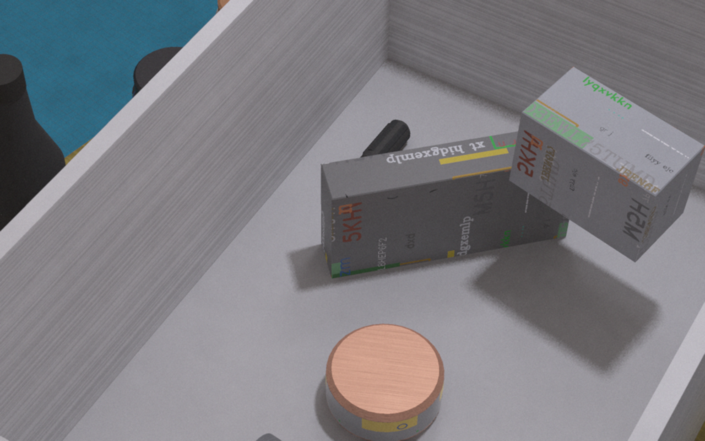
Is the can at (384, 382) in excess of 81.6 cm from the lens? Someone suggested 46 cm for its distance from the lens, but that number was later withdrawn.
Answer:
yes
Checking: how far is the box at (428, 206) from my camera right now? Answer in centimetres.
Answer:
110.5 cm
